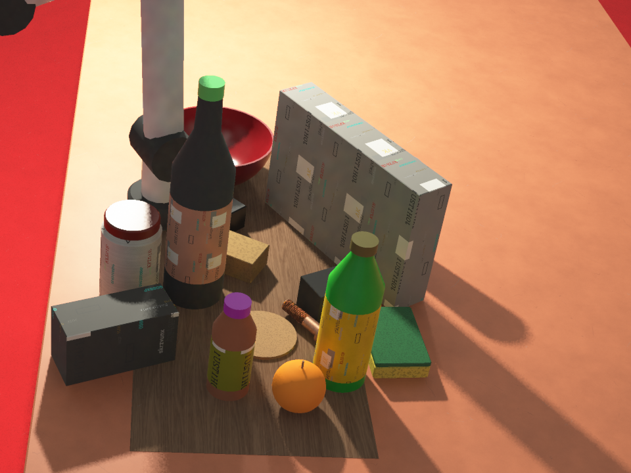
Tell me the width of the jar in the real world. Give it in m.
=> 0.07 m
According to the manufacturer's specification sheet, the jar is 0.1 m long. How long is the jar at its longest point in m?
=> 0.1 m
